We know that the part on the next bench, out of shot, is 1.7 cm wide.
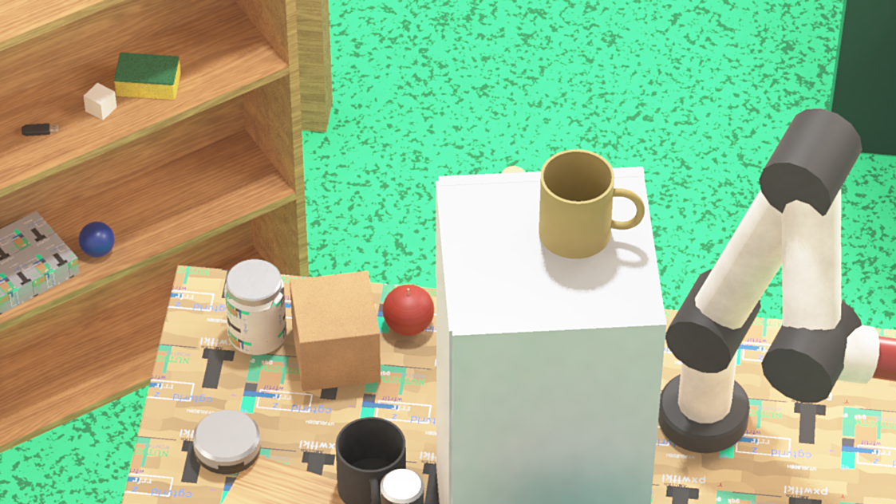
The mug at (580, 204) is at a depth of 334 cm.
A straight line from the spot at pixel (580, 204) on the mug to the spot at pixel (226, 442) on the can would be 74 cm long.
